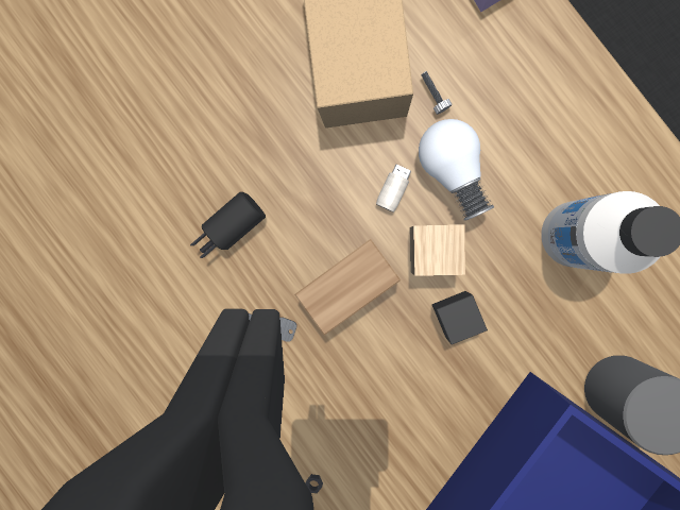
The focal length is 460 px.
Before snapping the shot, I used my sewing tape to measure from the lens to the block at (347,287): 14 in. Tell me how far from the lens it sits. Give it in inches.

14 in.

